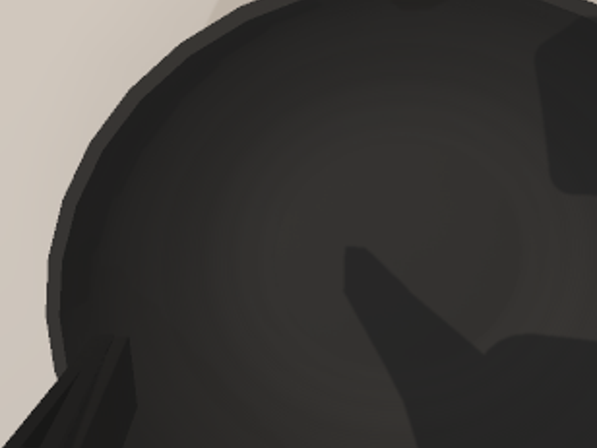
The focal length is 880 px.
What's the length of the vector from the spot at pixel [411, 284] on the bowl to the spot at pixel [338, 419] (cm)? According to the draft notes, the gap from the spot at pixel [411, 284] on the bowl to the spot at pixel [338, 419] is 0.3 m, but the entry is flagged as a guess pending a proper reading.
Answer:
4.6 cm
